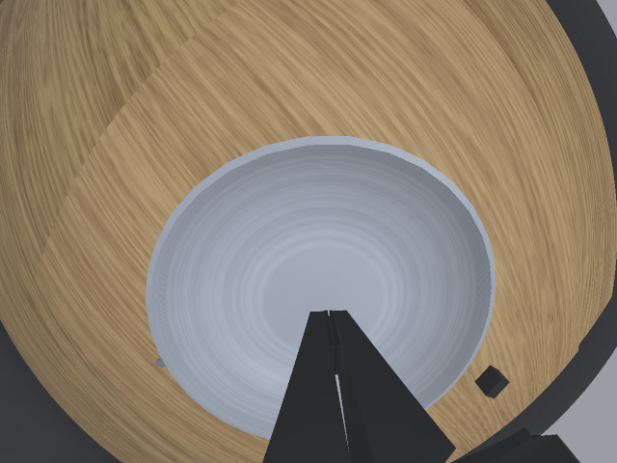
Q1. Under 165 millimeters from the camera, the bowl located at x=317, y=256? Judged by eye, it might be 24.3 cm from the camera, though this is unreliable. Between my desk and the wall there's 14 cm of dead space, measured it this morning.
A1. yes

